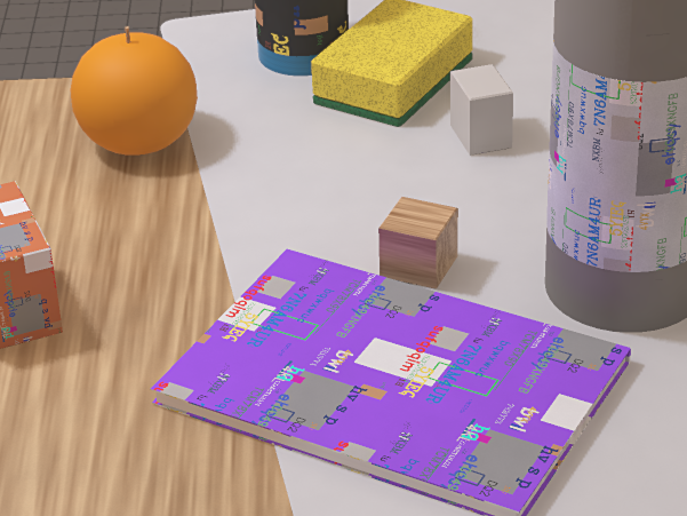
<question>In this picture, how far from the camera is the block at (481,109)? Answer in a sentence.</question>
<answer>The scene depth at the block at (481,109) is 118.2 centimeters.</answer>
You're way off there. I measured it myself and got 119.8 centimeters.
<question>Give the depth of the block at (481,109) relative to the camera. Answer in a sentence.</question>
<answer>The z-distance from the camera to the block at (481,109) is 119.8 centimeters.</answer>
